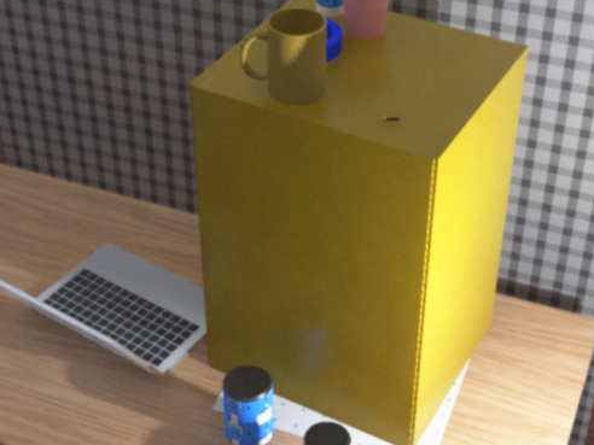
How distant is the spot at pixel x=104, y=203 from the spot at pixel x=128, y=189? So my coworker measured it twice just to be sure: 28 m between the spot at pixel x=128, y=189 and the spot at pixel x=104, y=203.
About 28 centimetres, going by the photo. Is 28 m a typo?
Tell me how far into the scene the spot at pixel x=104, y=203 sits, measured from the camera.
221 centimetres
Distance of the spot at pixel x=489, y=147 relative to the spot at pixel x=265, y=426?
53 centimetres
